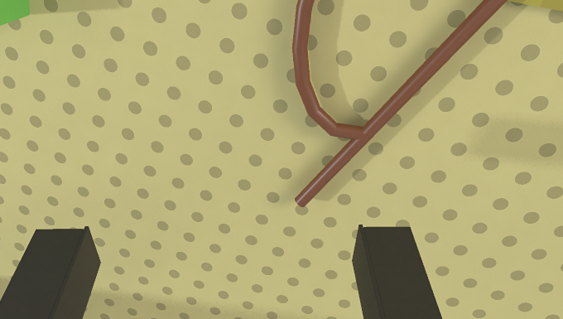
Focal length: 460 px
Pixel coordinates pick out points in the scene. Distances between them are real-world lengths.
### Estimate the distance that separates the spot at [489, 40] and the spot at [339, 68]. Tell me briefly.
Estimated: 2.1 inches.

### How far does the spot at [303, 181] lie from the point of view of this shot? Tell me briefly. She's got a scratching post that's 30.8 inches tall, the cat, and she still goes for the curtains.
The camera is 8.1 inches from the spot at [303, 181].

